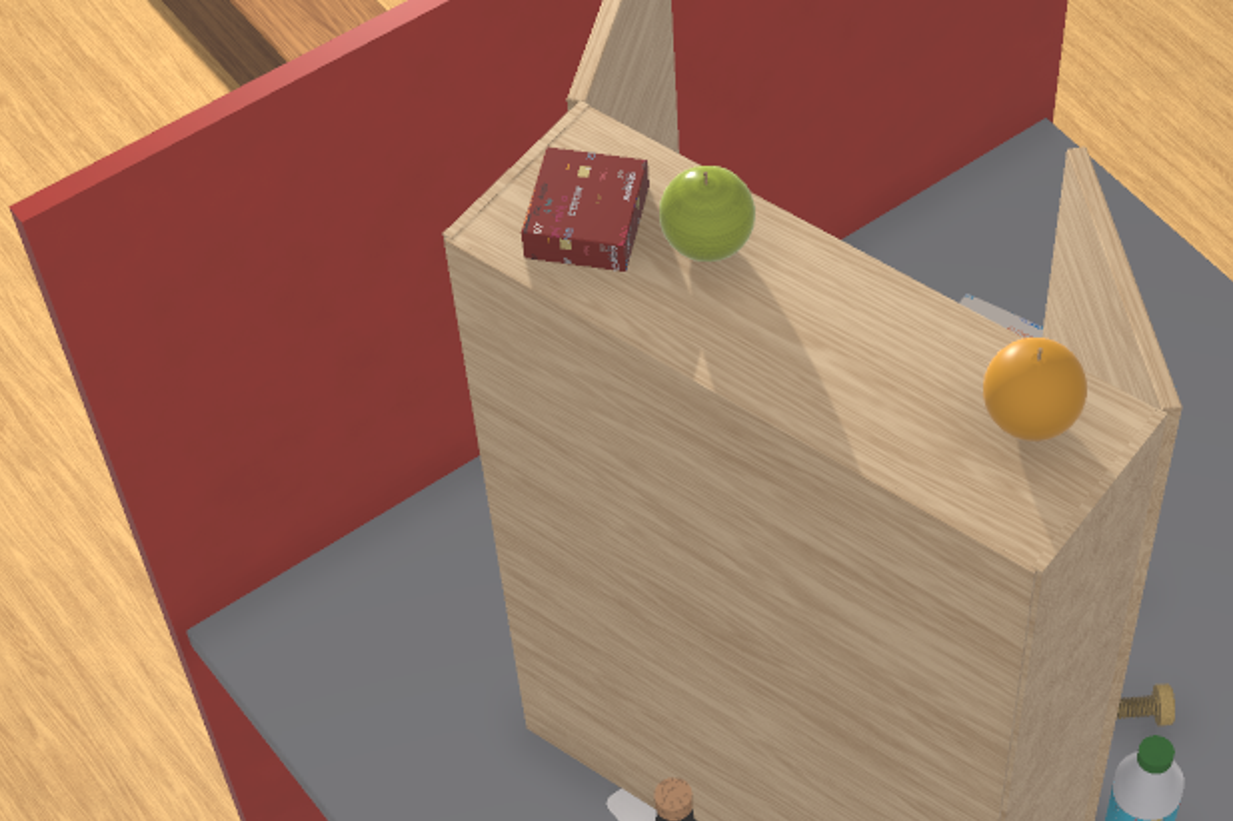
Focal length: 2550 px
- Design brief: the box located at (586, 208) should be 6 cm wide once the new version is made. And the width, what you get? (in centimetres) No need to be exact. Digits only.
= 8
